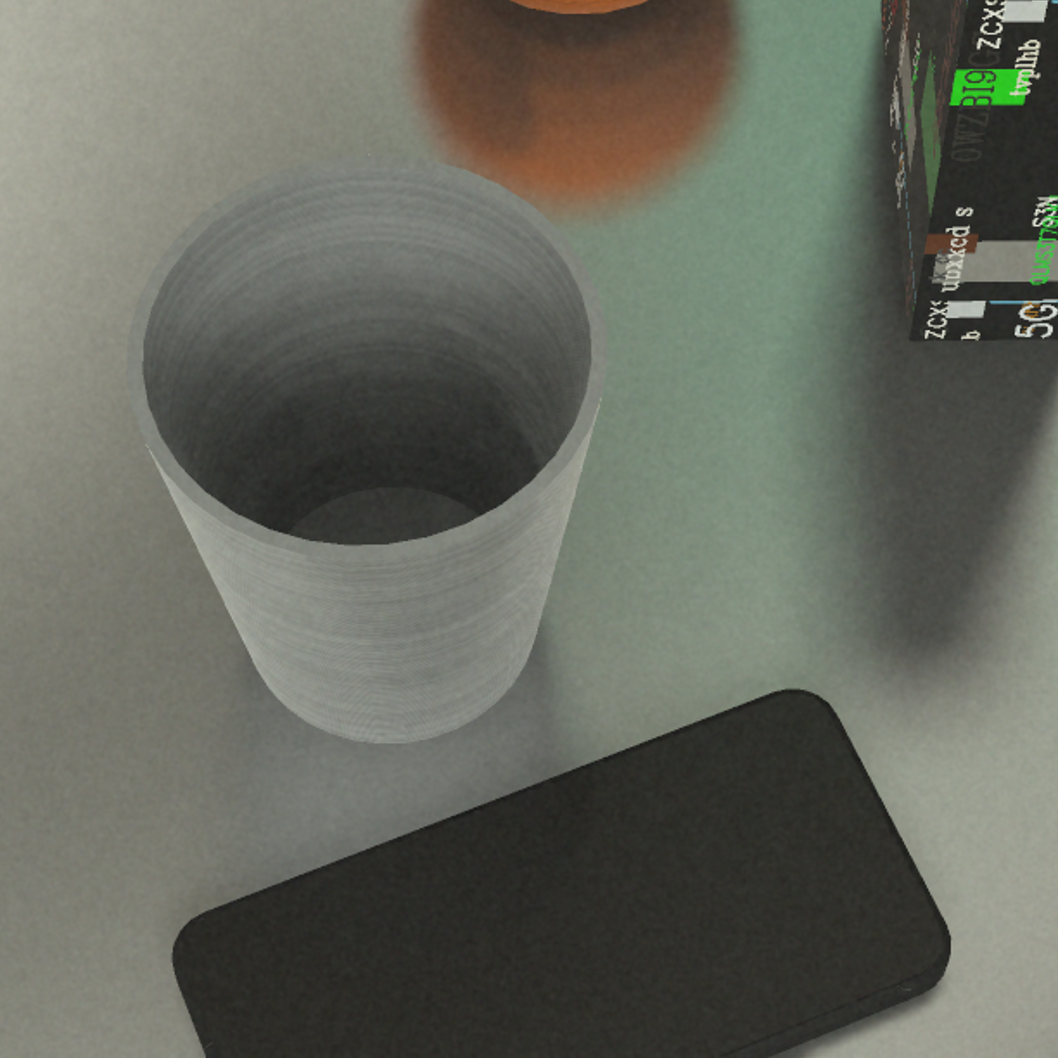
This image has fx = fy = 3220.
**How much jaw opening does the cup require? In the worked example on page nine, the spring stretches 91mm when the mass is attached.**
86mm

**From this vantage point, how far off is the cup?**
682mm

